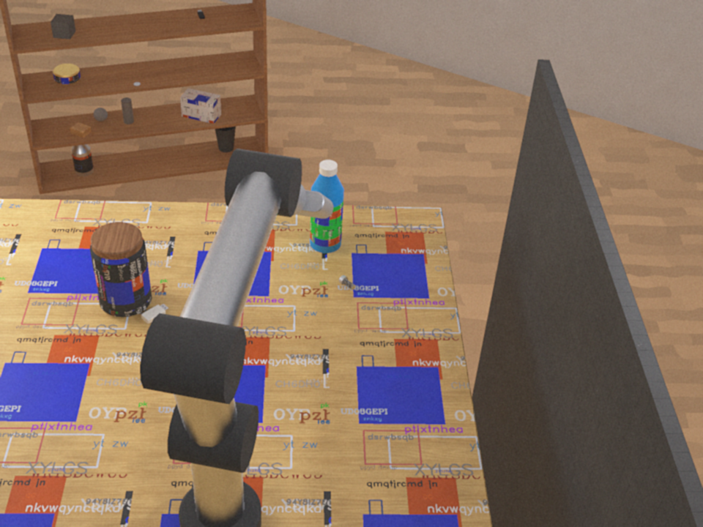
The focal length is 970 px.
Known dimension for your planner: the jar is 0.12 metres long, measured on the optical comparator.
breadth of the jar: 0.06 metres
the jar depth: 1.17 metres
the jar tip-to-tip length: 0.12 metres
